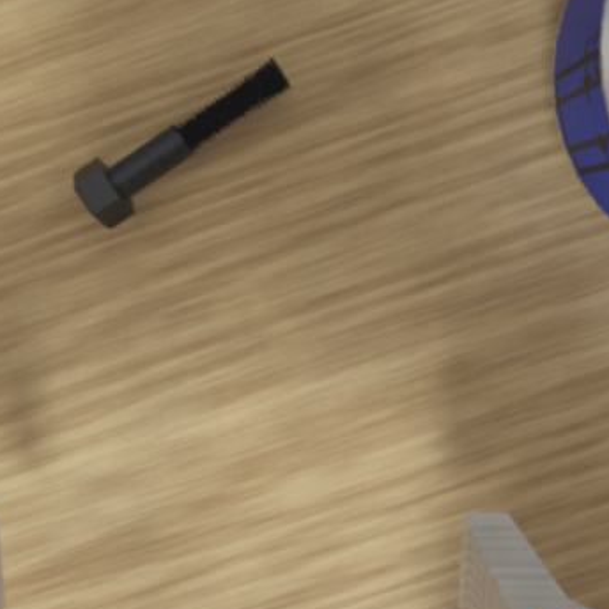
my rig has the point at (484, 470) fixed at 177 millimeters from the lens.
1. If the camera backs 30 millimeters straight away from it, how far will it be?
207 millimeters
